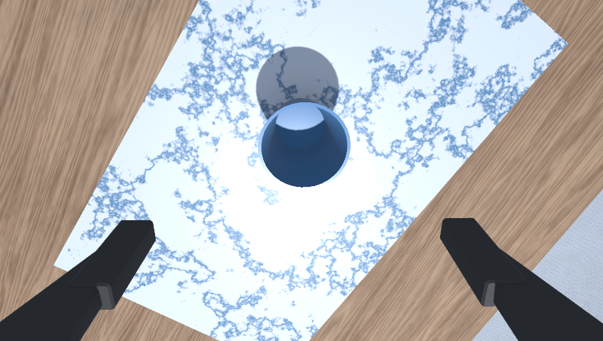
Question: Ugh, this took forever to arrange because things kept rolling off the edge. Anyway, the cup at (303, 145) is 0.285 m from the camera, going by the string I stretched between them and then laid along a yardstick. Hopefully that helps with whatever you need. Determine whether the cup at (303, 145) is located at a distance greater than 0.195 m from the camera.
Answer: yes

